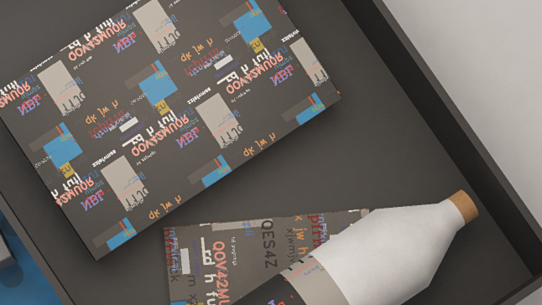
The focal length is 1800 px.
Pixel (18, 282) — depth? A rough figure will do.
6 ft
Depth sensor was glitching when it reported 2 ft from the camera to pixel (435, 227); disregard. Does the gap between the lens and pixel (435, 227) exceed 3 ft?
yep
